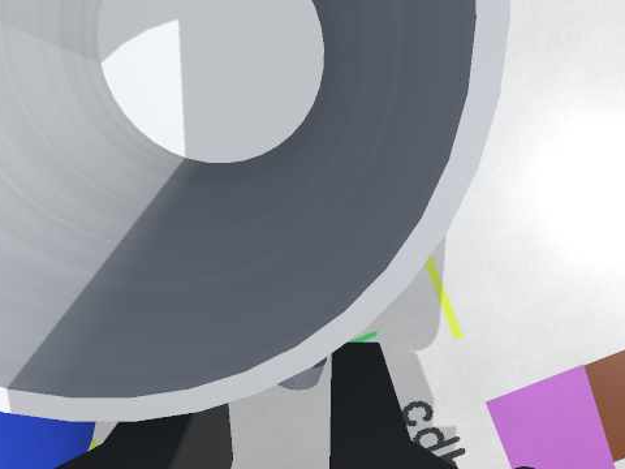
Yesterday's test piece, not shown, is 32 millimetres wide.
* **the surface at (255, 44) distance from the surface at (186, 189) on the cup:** 35 millimetres
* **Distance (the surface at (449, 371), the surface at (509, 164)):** 60 millimetres
